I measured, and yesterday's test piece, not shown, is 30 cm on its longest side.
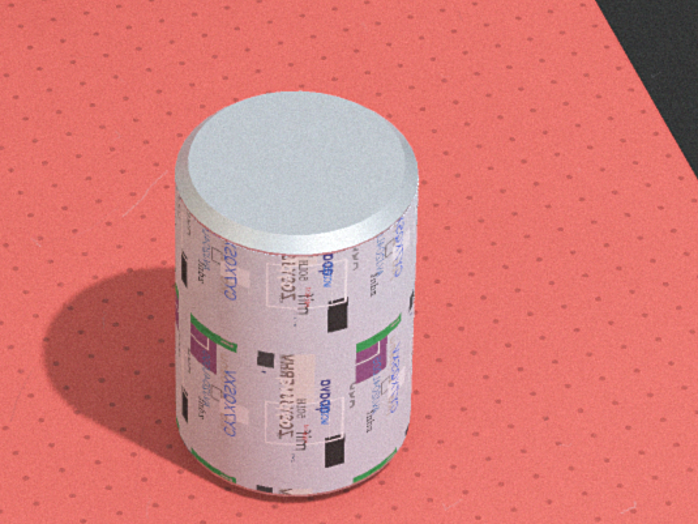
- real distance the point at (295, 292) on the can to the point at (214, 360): 5 cm
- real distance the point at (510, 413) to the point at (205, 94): 18 cm
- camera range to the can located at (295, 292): 163 cm
